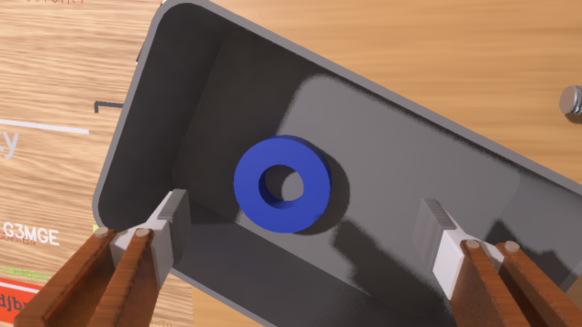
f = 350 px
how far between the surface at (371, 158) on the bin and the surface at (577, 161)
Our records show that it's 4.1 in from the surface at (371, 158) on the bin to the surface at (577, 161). 4.1 in.
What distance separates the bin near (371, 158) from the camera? 7.9 in.
